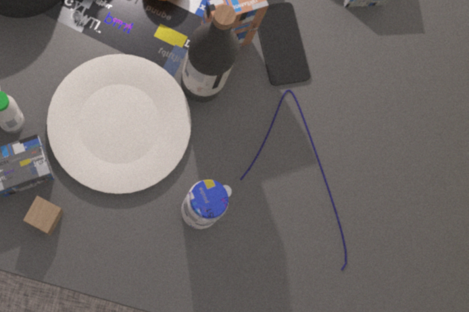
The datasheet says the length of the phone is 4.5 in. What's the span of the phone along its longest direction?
4.5 in

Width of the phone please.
2.2 in

